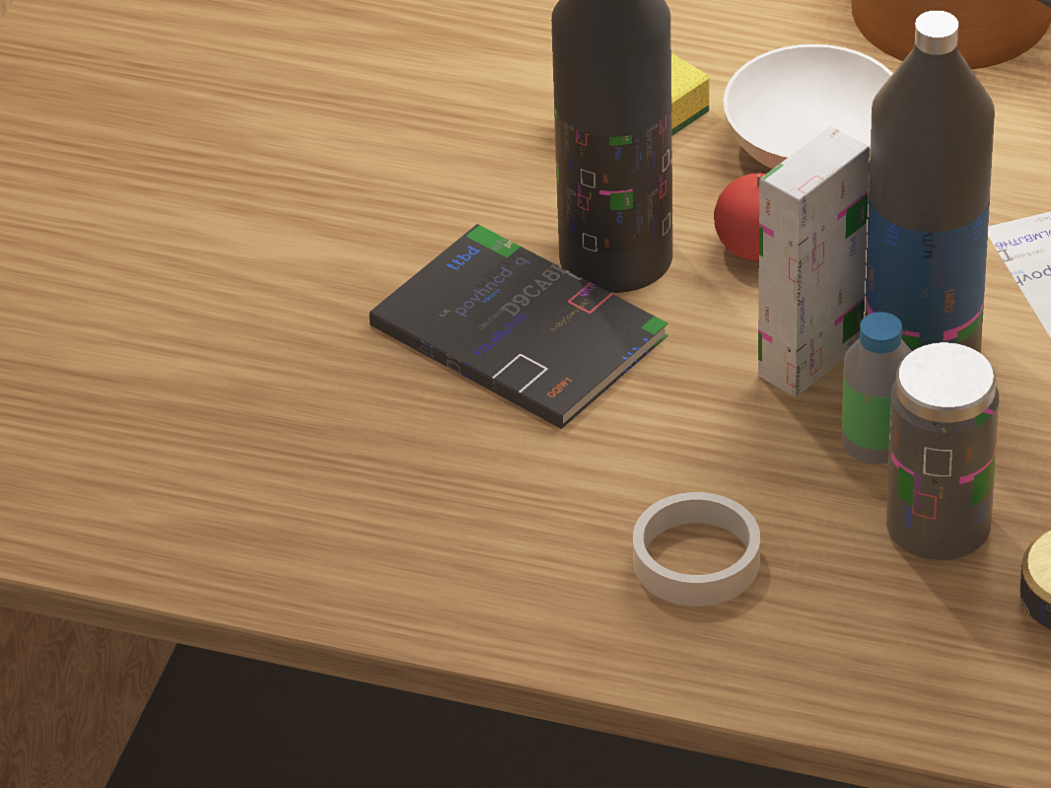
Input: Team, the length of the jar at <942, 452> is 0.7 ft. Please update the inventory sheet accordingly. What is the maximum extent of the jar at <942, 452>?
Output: 0.7 ft
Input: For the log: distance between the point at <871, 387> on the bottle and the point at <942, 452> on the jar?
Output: 0.5 ft
